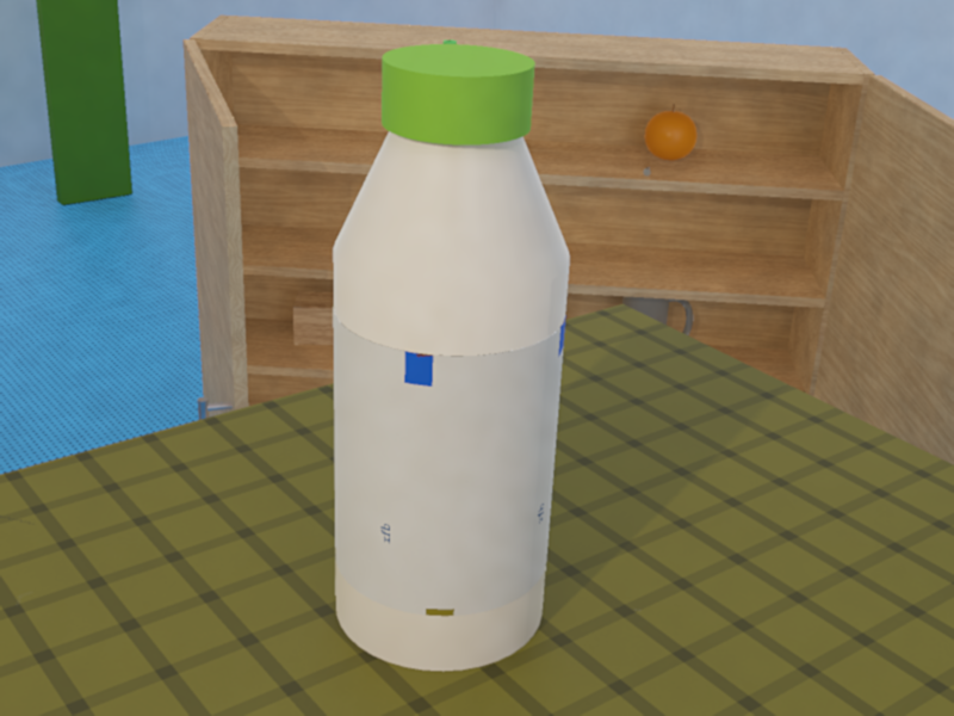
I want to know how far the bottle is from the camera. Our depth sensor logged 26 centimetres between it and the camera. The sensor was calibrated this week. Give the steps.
Distance from the camera = 26.0 cm (your figure)
There's nothing to calculate: the depth is 26.0 cm.
